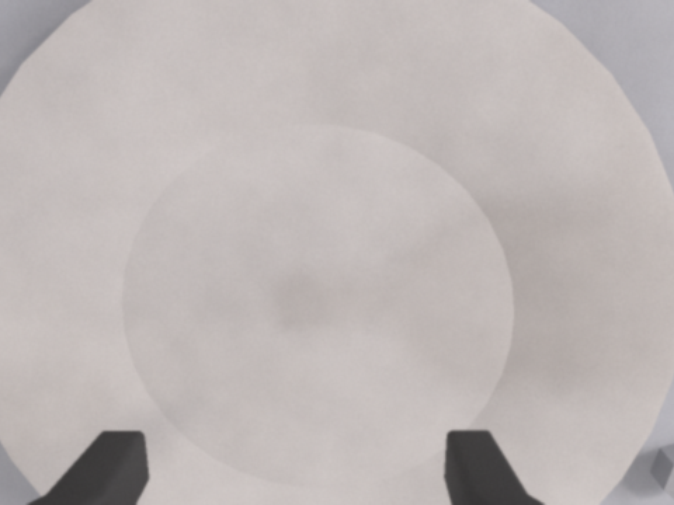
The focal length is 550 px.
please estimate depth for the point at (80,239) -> Roughly 17.9 cm.
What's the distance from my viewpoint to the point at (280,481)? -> Roughly 20.7 cm.
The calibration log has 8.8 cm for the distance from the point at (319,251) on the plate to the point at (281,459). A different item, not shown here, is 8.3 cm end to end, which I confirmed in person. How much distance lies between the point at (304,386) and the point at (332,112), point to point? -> Roughly 10.2 cm.
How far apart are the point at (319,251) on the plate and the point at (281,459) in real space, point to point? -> 8.8 cm.
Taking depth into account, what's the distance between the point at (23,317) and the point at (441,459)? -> Roughly 16.4 cm.
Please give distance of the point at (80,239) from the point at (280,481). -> Roughly 12.2 cm.
